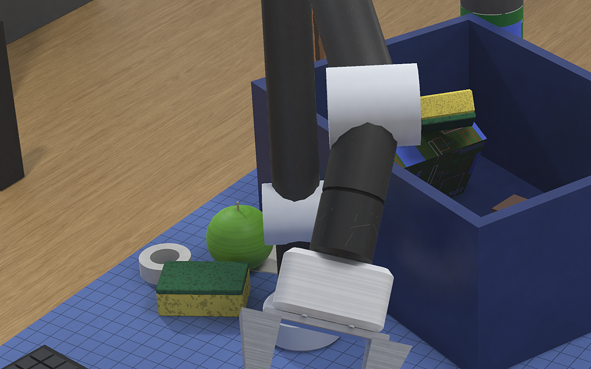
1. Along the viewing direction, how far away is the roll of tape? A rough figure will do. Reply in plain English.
The camera is 1.9 m from the roll of tape.
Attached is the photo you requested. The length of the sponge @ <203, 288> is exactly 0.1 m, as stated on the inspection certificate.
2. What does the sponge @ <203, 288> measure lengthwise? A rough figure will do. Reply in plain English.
I'll go with the given 0.1 m.
